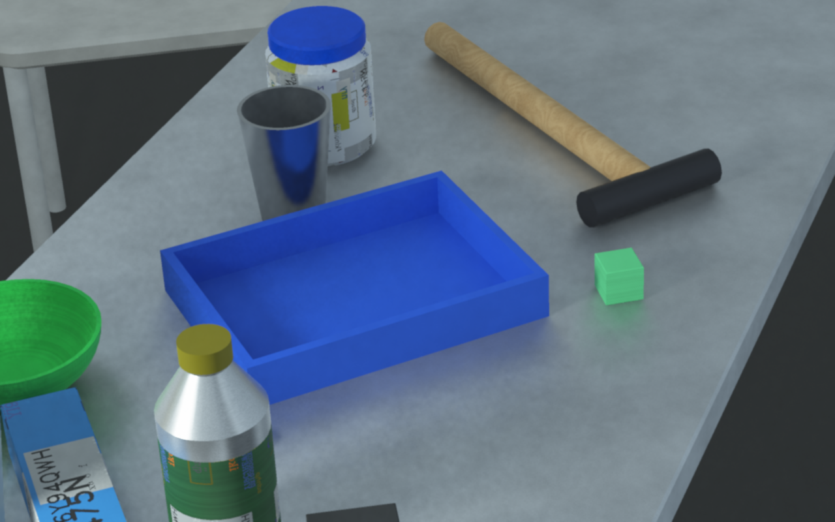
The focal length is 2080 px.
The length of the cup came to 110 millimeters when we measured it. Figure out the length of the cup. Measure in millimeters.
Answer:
110
